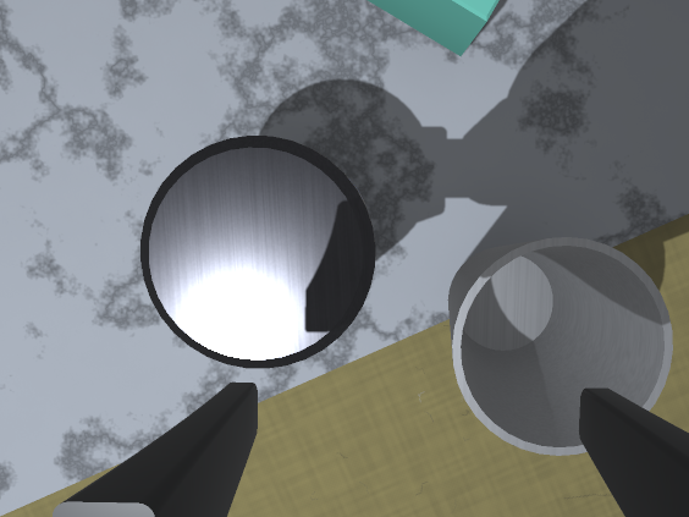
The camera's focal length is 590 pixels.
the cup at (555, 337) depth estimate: 27.8 cm
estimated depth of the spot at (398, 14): 27.1 cm
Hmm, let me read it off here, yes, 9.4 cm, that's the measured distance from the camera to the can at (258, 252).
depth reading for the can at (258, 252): 9.4 cm
